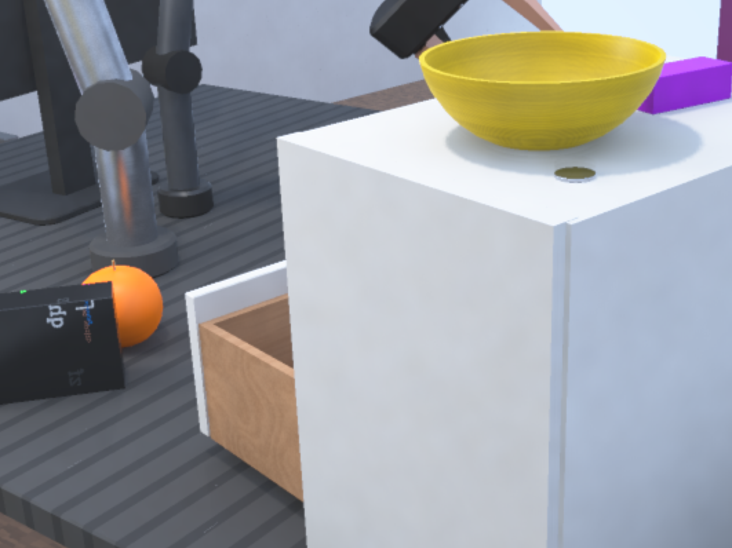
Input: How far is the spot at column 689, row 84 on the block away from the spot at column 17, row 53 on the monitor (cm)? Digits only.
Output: 101.3
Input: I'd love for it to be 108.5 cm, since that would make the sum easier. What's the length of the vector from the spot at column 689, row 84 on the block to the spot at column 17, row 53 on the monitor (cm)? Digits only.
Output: 101.3
